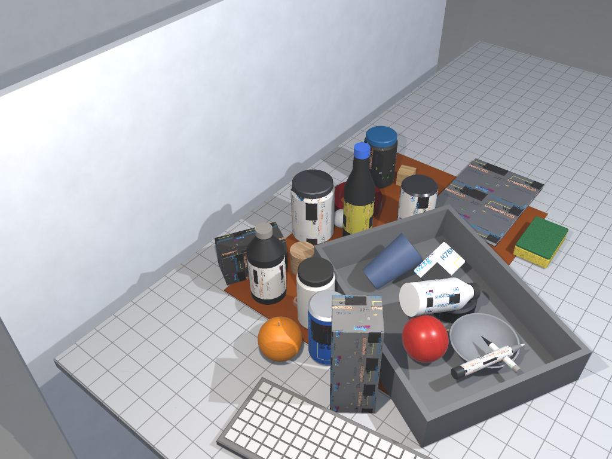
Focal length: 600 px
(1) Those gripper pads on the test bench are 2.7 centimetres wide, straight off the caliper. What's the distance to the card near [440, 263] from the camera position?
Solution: The camera is 110.8 centimetres from the card near [440, 263].
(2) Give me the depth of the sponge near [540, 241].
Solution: The camera is 119.2 centimetres from the sponge near [540, 241].
